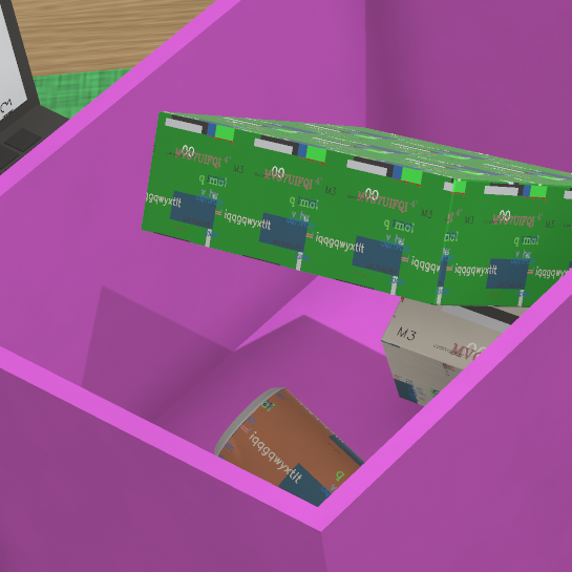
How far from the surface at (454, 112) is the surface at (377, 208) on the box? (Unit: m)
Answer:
roughly 0.31 metres
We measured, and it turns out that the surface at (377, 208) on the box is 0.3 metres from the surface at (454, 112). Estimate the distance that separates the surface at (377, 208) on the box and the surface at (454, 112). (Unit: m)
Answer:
0.3 metres
